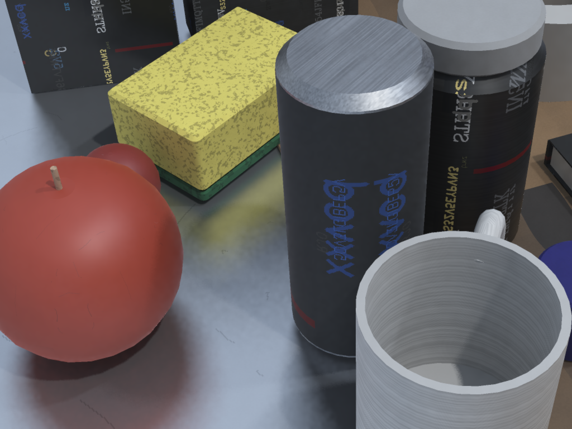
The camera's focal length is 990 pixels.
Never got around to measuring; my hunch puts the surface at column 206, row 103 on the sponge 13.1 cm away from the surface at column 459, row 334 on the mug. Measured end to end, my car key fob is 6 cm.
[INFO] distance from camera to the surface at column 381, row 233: 35.1 cm
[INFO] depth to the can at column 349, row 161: 32.6 cm
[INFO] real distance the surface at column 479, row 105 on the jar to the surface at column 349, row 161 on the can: 7.1 cm
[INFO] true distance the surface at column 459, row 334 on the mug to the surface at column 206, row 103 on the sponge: 16.6 cm
